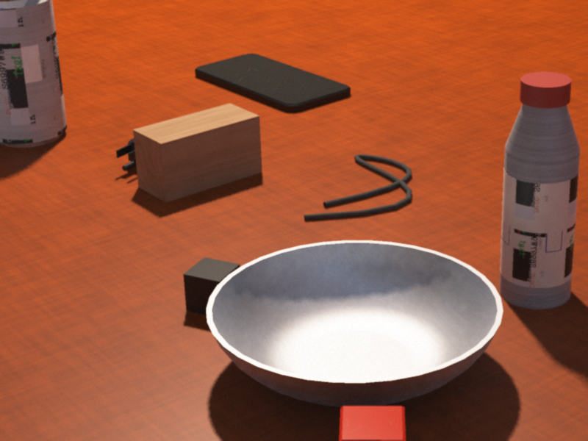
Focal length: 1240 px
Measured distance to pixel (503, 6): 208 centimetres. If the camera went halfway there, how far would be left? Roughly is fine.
104 centimetres
